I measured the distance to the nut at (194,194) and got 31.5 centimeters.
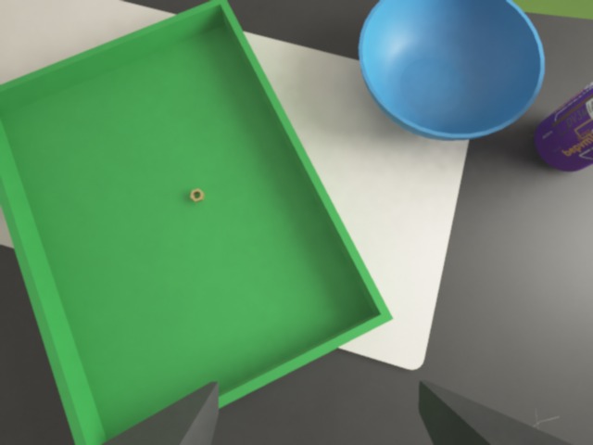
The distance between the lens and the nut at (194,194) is 31.5 centimeters.
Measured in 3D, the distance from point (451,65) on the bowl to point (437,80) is 2 centimeters.
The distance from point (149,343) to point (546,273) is 31.8 centimeters.
